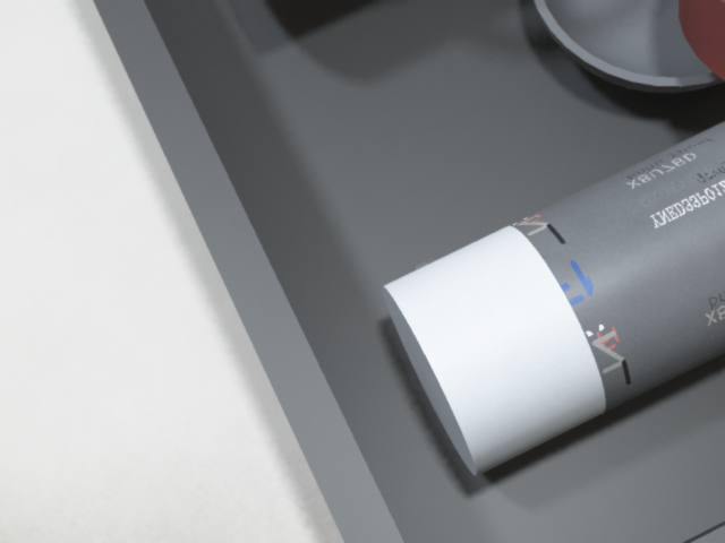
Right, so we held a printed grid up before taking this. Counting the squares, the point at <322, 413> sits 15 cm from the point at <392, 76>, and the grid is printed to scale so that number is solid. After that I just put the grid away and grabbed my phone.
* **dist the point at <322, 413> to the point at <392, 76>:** 15 cm
